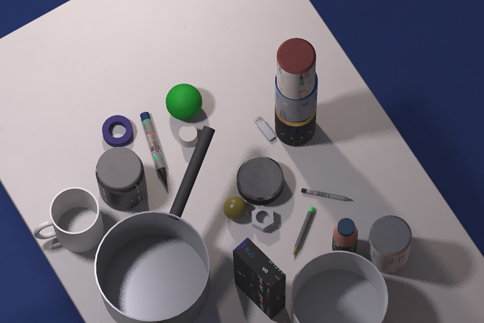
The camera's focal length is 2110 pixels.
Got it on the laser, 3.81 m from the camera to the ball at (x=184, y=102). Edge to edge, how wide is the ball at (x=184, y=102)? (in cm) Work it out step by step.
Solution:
Depth = 381.0 cm, as given
Edge pixels: (166, 102), (201, 102)
Apparent span = 201 - 166 = 35 px
Real span = depth * apparent span / focal length = 381.0 * 35 / 2110 = 6.3 cm
